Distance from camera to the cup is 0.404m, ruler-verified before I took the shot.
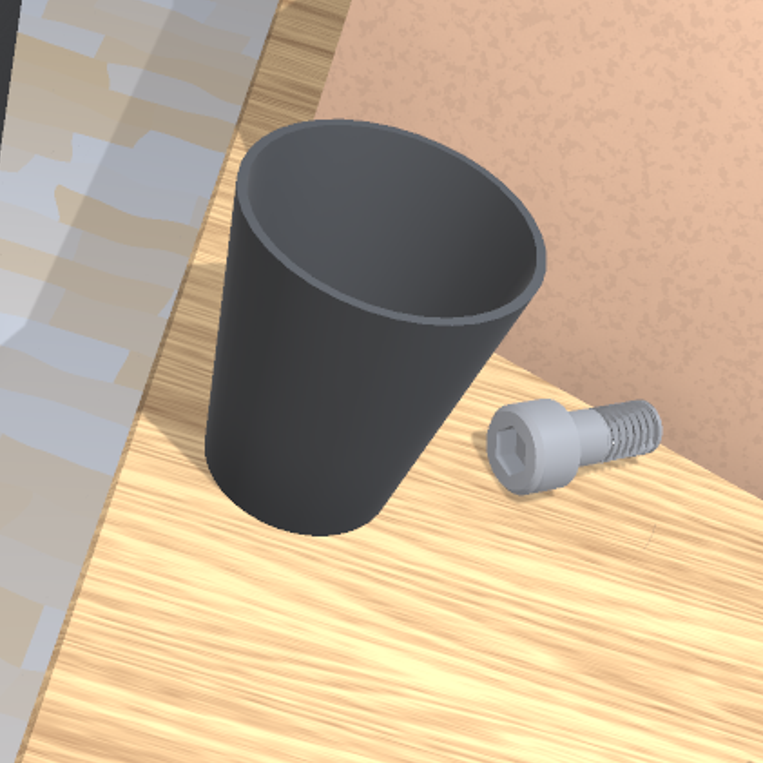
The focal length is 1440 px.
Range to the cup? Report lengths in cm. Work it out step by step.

Depth ~ 40.4 cm (as stated)
There's nothing to calculate: the depth is 40.4 cm.
